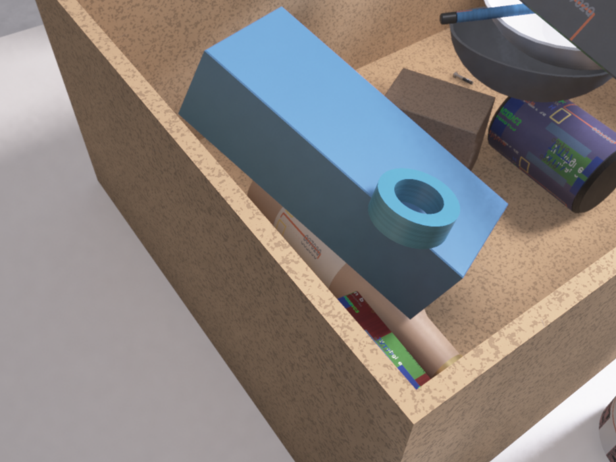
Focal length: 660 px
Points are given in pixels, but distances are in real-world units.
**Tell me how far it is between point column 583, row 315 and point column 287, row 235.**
About 26.4 centimeters

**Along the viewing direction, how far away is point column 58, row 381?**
About 48.9 centimeters

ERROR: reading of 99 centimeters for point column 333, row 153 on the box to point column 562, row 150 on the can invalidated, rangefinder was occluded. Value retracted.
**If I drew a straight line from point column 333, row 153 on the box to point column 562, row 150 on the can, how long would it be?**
About 23.9 centimeters

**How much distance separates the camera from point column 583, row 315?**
About 30.3 centimeters

